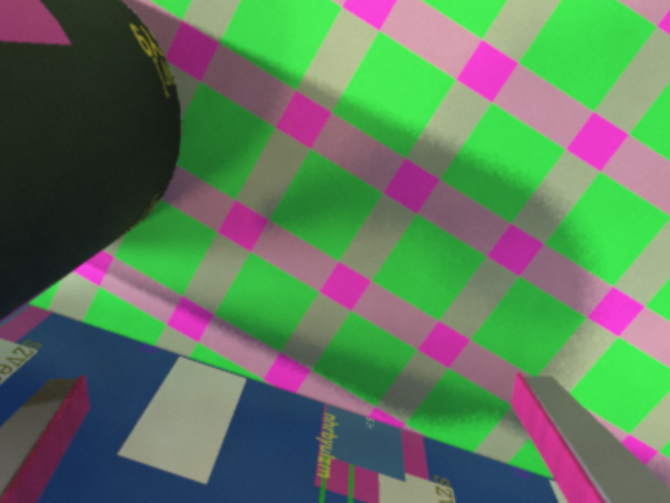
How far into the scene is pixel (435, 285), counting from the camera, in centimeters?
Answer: 18.6 centimeters
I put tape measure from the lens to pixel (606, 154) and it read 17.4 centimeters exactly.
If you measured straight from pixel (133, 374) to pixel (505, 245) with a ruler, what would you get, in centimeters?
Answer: 11.1 centimeters
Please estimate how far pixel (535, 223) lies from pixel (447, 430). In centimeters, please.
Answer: 6.9 centimeters
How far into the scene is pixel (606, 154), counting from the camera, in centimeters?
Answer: 17.4 centimeters
